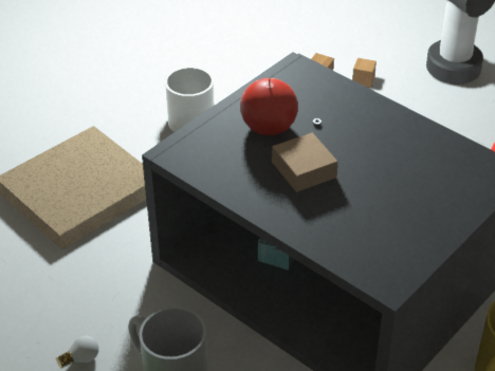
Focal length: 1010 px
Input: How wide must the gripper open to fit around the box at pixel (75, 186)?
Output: 0.18 metres
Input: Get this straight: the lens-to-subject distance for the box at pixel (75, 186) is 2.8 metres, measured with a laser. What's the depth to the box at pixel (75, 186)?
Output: 2.8 metres
